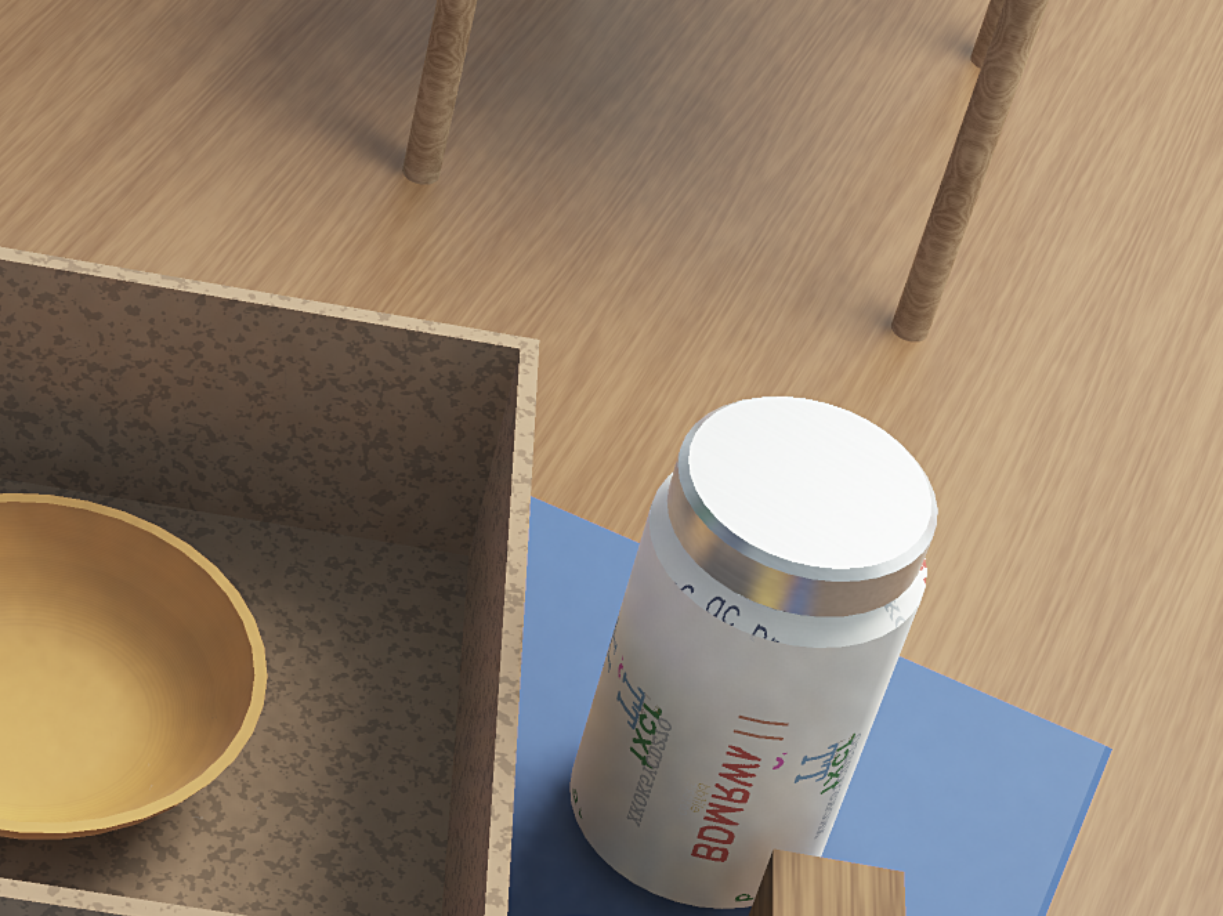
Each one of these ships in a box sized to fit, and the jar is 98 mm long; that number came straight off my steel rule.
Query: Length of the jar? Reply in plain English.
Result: Along its longest axis, the jar measures 98 mm.
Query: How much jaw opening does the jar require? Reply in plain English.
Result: The span of the jar from edge to edge is 50 mm.
